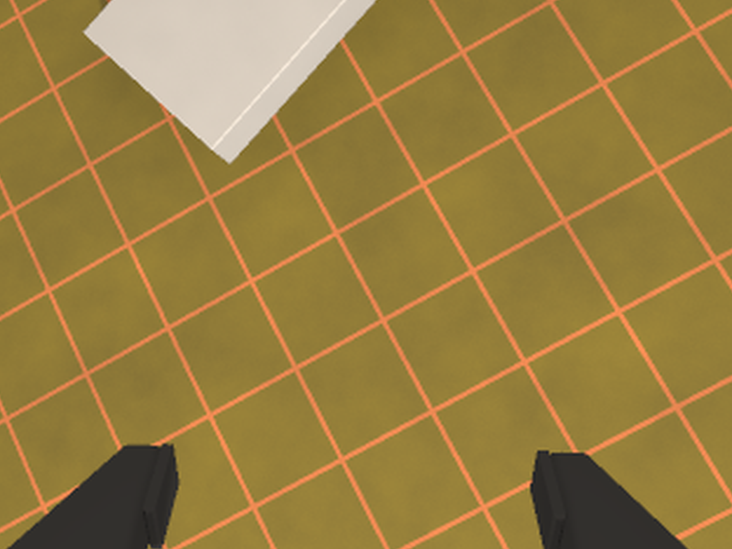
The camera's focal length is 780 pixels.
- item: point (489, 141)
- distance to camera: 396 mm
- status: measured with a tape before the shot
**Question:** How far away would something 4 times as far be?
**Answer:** 1584 mm

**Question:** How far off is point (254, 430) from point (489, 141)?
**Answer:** approximately 188 mm

